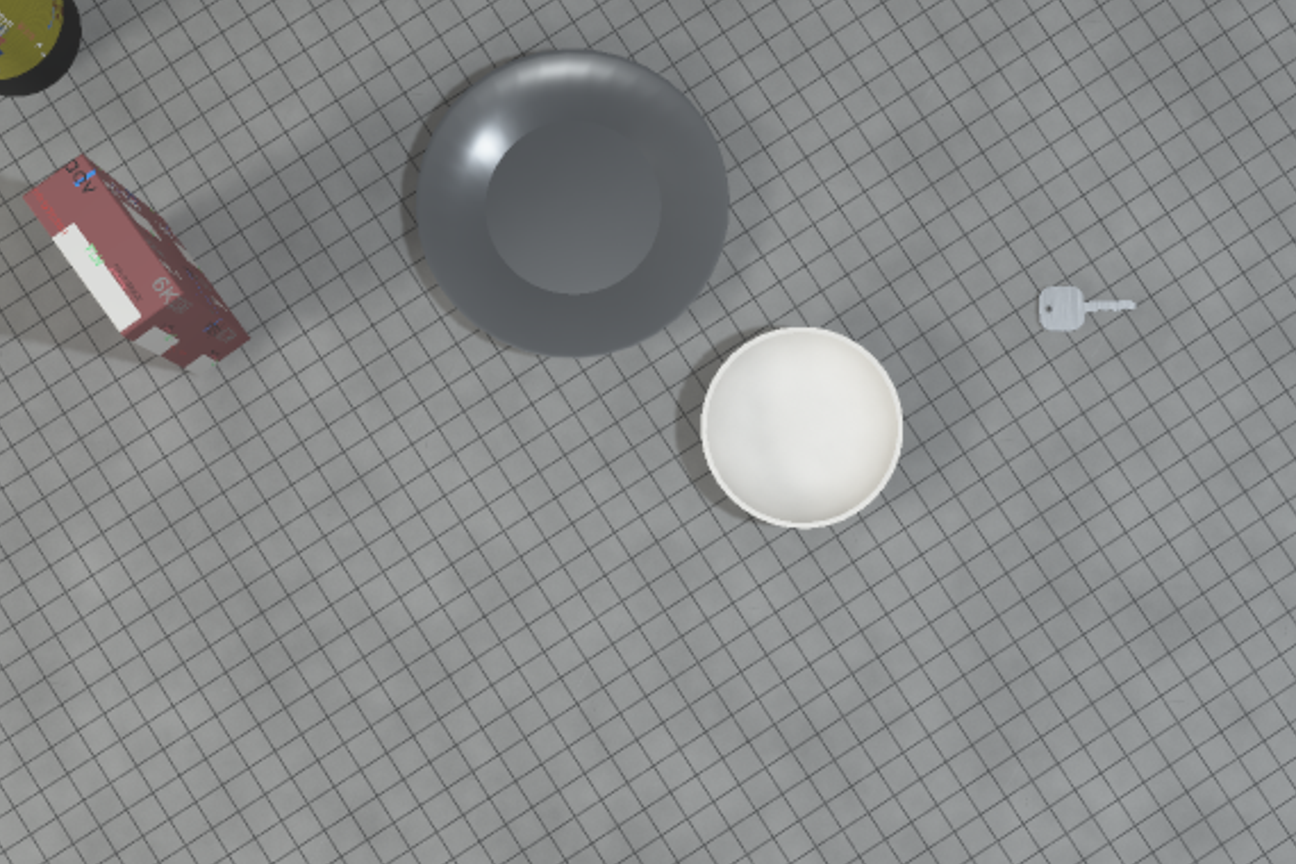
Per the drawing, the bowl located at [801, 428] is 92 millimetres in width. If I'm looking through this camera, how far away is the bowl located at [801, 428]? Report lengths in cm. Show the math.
Physical span ≈ 9.2 cm (from the question)
Opposite edges: (701, 427), (901, 427)
Span in the image = 901 − 701 = 200 px
Focal length ≈ 2120 px
Distance from the camera = focal length × physical span ÷ span in the image = 2120 × 9.2 ÷ 200 = 97.5 cm
